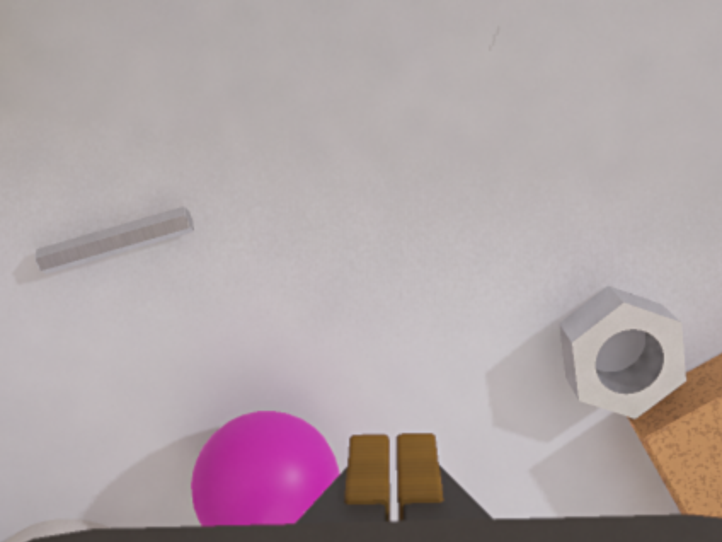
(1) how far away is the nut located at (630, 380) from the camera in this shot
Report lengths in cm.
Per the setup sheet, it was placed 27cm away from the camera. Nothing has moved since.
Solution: 27
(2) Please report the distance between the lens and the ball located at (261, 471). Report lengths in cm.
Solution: 24.4
